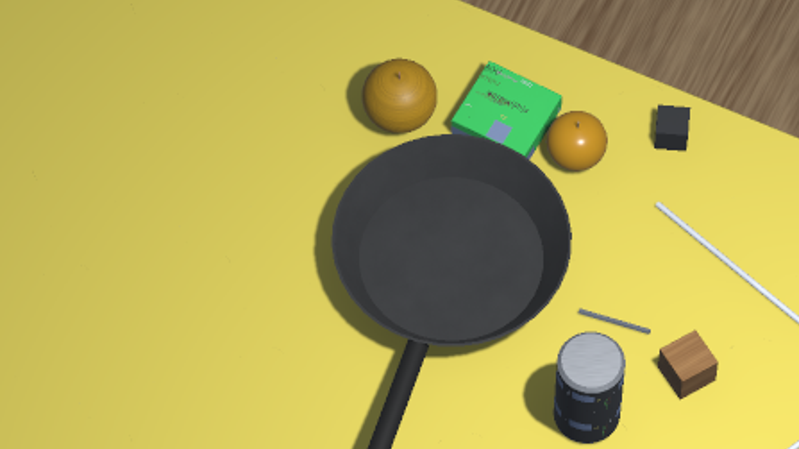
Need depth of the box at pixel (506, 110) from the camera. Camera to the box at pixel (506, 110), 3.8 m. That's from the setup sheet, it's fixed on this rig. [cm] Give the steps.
Depth = 380.0 cm, as given
Answer: 380.0 cm
